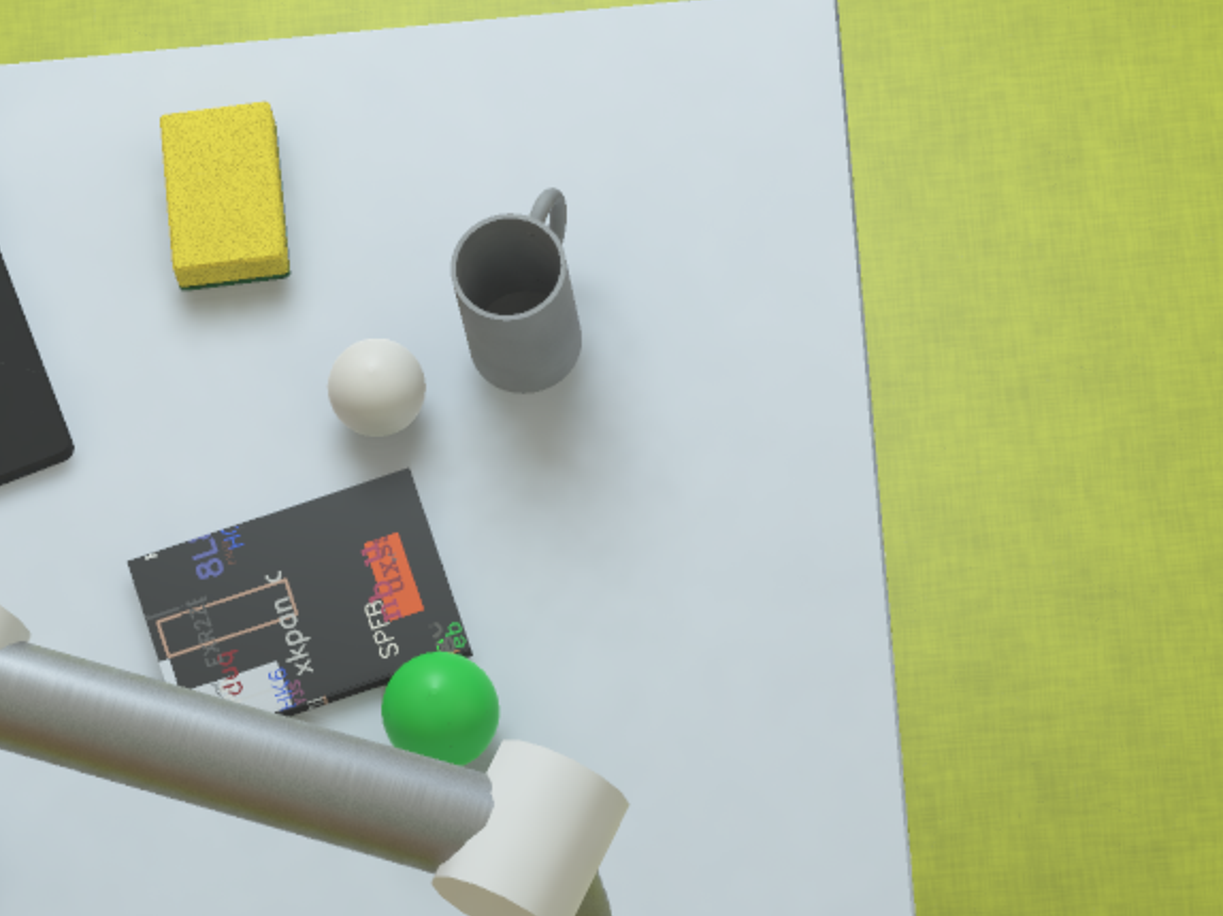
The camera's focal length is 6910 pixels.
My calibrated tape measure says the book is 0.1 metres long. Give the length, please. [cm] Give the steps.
Actual size = 10.0 cm (your figure)
Answer: 10.0 cm
